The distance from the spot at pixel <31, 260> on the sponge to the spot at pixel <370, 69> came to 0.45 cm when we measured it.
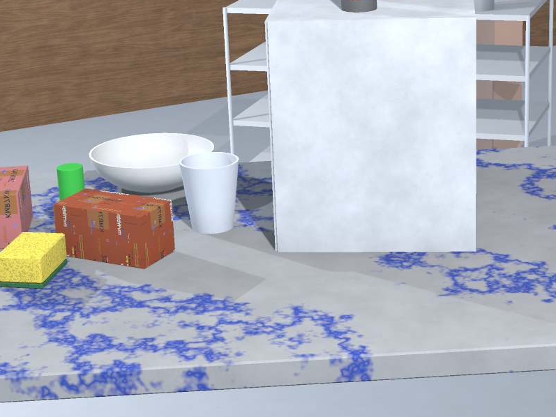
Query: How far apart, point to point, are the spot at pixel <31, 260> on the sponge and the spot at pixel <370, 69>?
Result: About 0.45 meters, going by the photo. Is 0.45 cm a typo?
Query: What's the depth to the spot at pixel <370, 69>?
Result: 1.7 meters.
